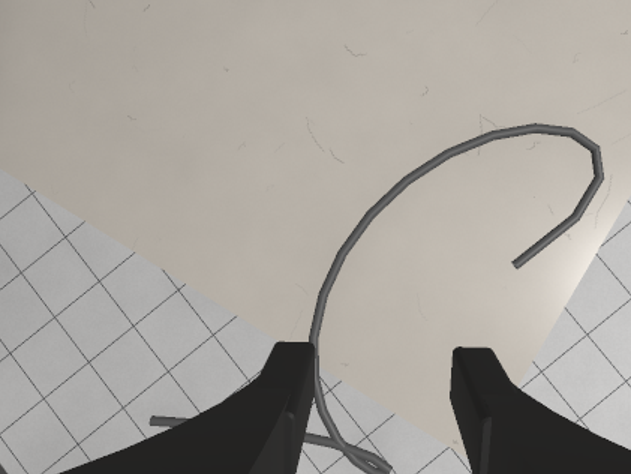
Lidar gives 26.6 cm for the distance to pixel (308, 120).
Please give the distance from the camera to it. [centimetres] 26.6 cm.
